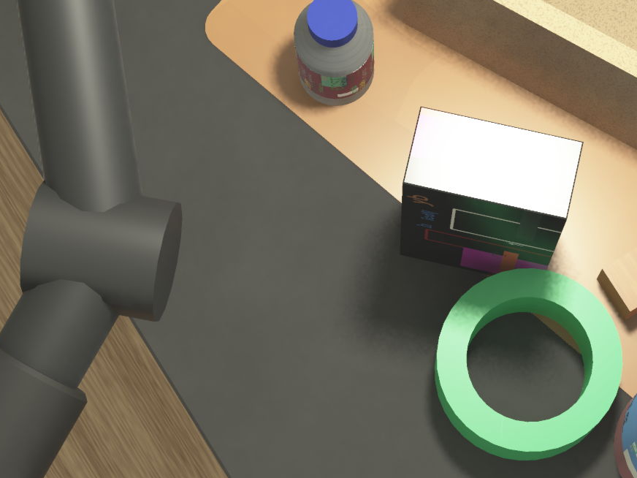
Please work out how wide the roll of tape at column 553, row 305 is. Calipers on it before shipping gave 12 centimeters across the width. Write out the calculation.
Physical span = 12.0 cm (as stated)
No estimate is needed, so the answer is 12.0 cm.
